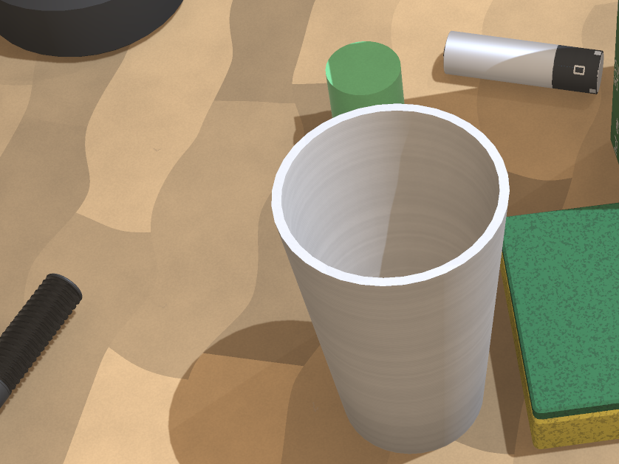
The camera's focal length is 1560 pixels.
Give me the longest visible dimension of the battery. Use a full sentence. The longest visible dimension of the battery is 0.066 m.
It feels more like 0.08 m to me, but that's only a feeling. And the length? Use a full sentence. The longest visible dimension of the battery is 0.066 m.
